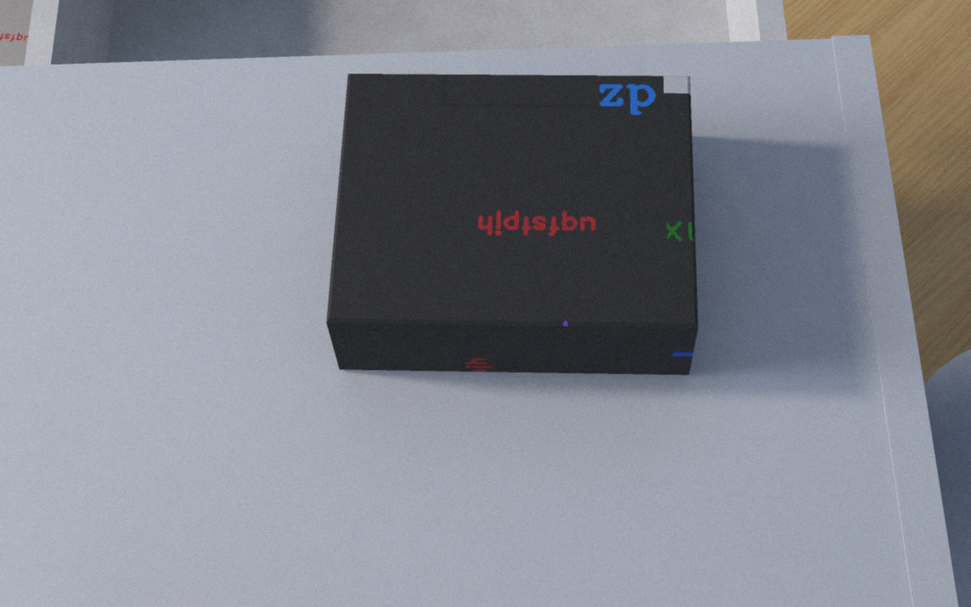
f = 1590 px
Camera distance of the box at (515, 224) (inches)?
15
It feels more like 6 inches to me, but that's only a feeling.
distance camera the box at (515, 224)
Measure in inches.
15
